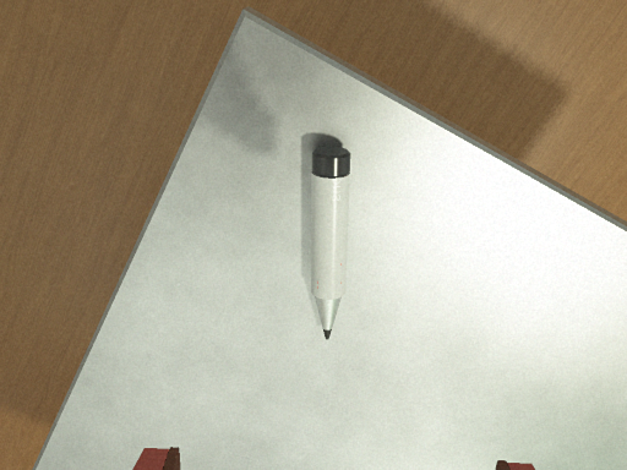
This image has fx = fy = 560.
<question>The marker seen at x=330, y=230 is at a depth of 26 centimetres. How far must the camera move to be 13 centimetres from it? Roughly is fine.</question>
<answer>13 centimetres</answer>
